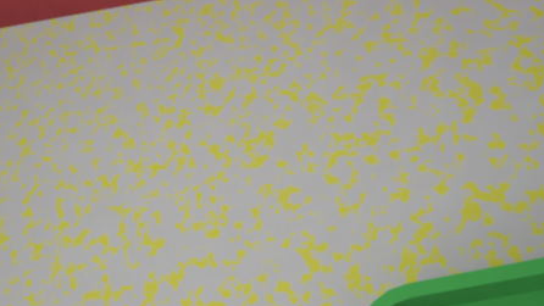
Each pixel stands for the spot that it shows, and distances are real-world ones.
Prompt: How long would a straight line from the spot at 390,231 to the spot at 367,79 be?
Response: 12 centimetres

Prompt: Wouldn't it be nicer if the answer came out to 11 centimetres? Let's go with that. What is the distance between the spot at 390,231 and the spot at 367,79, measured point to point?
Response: 12 centimetres

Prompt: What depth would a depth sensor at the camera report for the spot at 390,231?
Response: 27.9 centimetres

